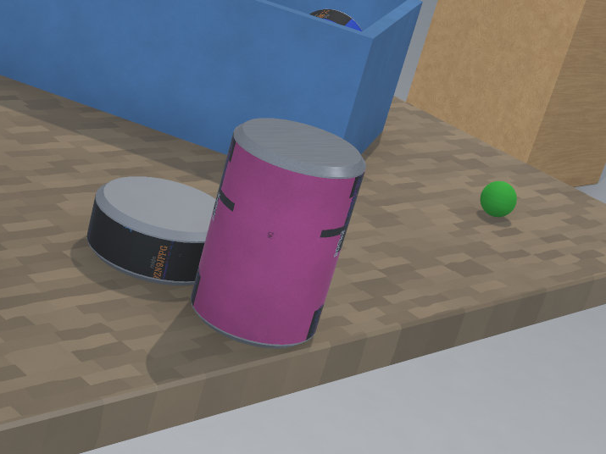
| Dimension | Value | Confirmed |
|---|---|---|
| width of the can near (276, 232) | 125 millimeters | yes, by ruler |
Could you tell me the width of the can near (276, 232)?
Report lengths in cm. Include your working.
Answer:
True size ≈ 12.5 cm (as stated)
Answer: 12.5 cm
